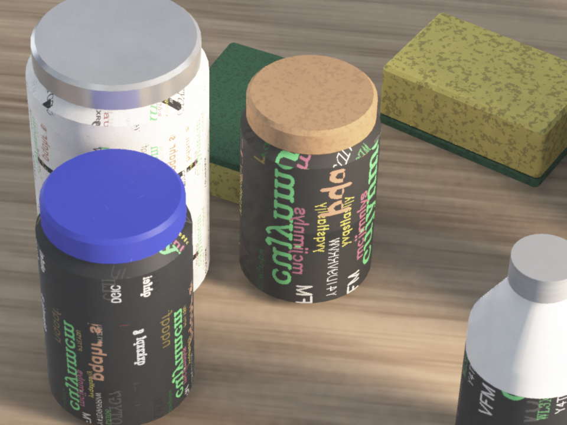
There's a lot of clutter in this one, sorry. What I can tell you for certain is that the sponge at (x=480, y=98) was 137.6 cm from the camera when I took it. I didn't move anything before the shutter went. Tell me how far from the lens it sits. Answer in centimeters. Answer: 137.6 cm
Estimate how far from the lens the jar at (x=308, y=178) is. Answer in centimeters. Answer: around 120.2 cm
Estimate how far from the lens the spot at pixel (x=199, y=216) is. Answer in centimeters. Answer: around 124.6 cm
